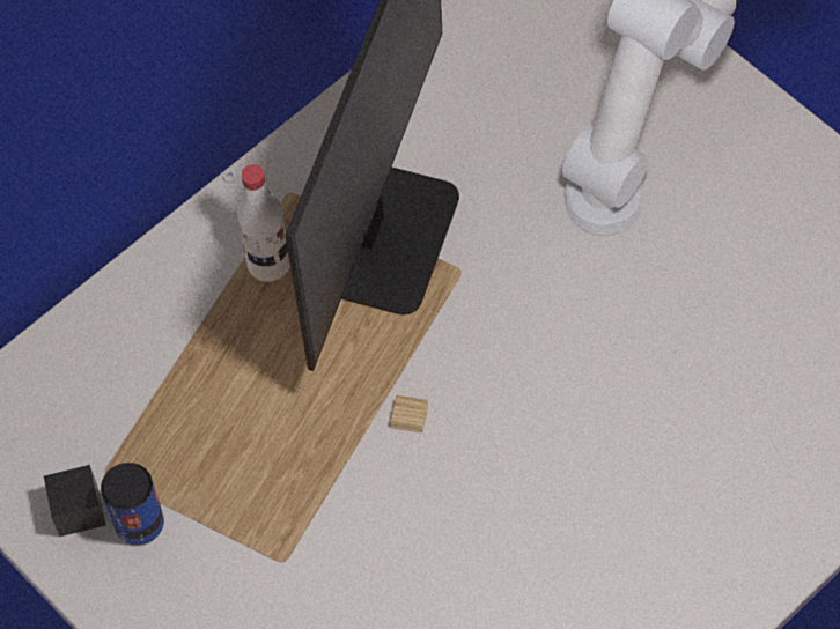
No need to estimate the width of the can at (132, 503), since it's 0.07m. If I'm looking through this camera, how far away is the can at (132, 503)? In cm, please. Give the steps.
Real size ≈ 7.0 cm, as given
Edge pixels: (107, 512), (157, 495)
Apparent size = √((157 − 107)² + (512 − 495)²) = 53 px
Focal length ≈ 2430 px
Depth = focal length × real size / apparent size = 2430 × 7.0 / 53 = 320.9 cm
